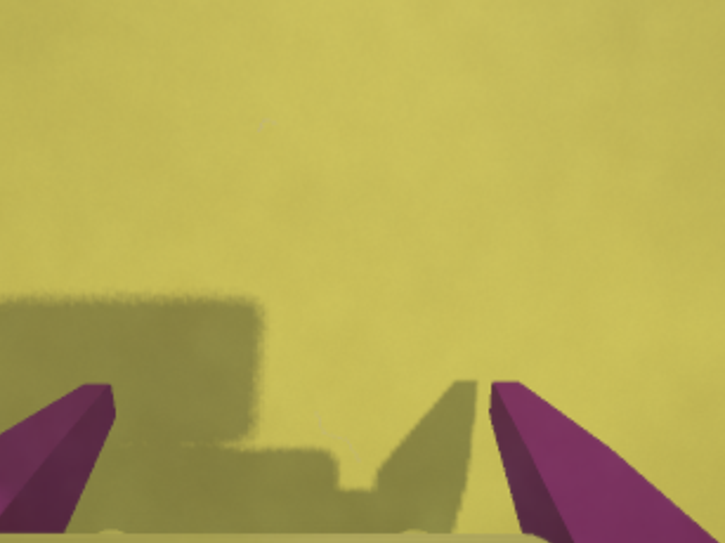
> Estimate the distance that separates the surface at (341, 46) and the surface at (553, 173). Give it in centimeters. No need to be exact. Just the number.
5
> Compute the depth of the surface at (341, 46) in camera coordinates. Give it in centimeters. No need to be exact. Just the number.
13
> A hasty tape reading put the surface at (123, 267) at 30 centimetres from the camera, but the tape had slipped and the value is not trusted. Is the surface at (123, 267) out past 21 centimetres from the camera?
no
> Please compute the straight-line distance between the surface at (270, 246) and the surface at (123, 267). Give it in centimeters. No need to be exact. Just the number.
3
